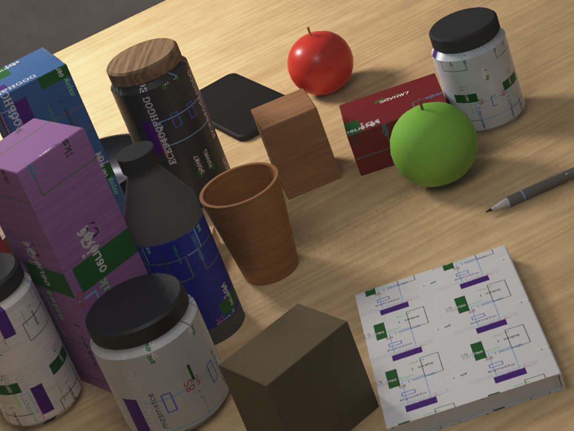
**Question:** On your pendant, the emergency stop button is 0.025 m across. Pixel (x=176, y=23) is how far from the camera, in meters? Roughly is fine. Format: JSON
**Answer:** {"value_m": 1.86}

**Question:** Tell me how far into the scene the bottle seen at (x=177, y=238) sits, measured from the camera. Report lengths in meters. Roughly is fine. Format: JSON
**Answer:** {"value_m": 1.15}

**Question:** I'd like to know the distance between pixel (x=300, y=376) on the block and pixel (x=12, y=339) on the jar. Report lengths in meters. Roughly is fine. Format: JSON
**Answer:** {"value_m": 0.25}

